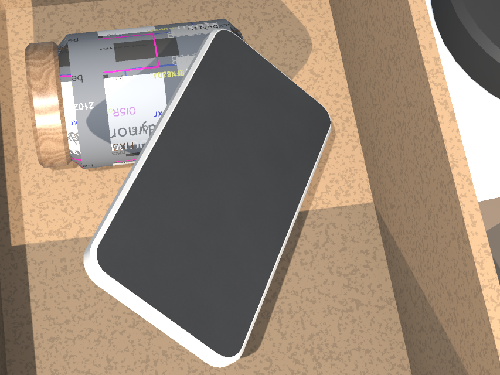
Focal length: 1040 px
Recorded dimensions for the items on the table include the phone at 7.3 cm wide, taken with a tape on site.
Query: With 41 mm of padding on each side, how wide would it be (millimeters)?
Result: 155 mm
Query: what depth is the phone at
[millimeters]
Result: approx. 421 mm
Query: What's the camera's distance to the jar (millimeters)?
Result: approx. 470 mm
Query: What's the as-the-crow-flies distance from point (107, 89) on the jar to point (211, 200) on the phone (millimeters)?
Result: approx. 84 mm
